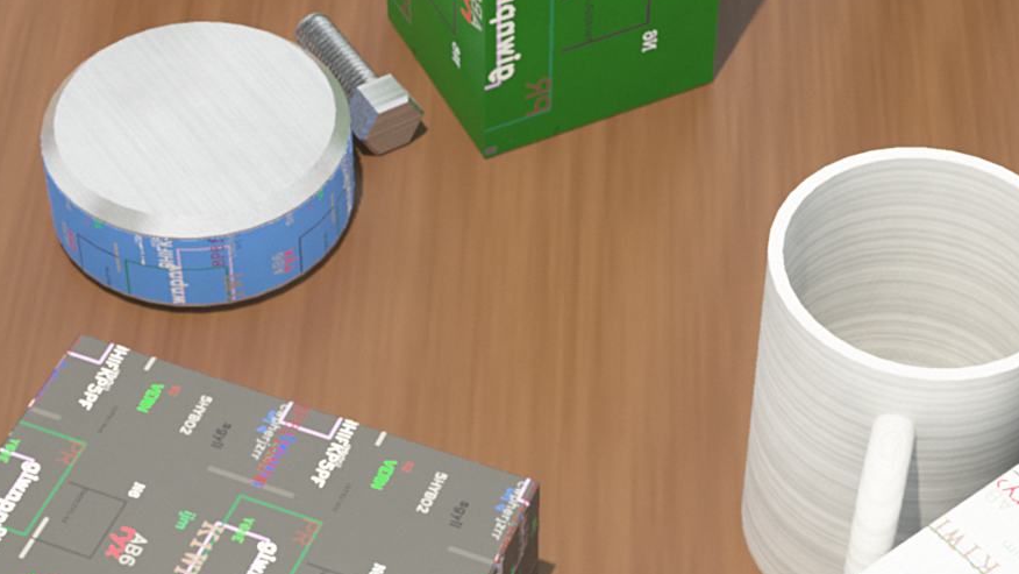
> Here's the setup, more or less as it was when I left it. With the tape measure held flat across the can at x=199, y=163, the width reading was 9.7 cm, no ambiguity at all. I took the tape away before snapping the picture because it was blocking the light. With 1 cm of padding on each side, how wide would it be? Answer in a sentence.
That would be 11.7 cm.
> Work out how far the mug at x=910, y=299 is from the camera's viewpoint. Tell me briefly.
83.4 cm.
